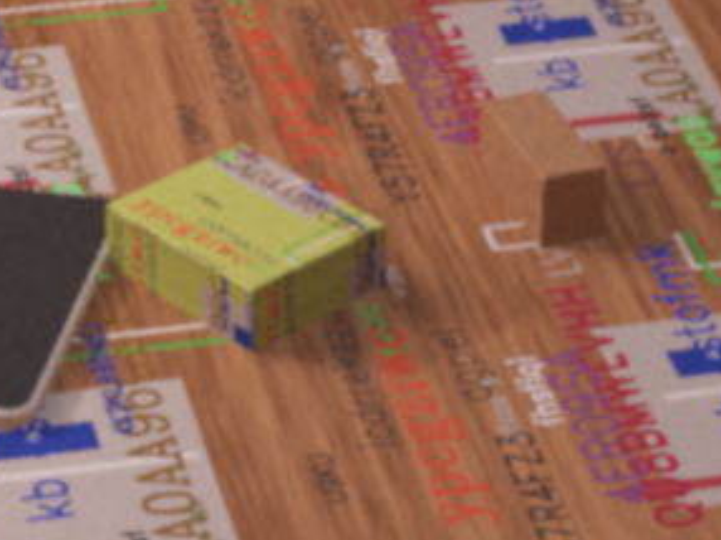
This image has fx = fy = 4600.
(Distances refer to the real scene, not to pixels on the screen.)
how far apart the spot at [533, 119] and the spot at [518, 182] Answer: About 0.03m.
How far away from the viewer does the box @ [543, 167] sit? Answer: Estimated at 1.78m.
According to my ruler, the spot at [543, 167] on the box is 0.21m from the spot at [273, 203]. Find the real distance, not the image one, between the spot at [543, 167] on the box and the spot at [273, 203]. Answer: It comes to 0.21m.
